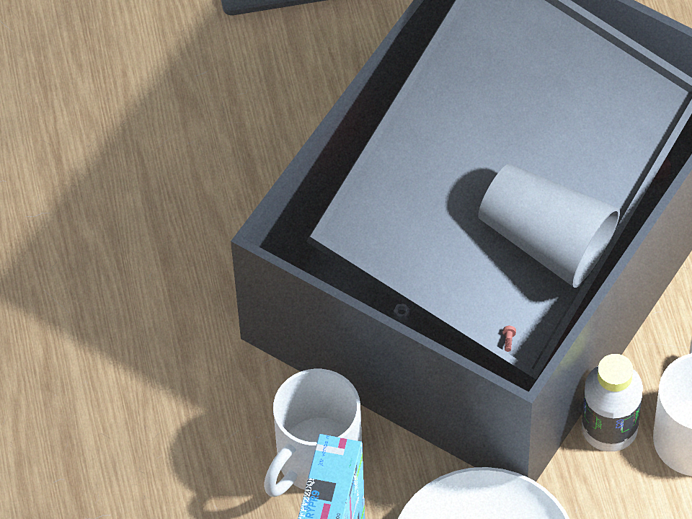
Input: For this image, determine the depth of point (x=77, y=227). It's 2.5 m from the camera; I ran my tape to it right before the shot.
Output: 2.5 m
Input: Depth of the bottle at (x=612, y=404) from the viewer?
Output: approximately 2.3 m
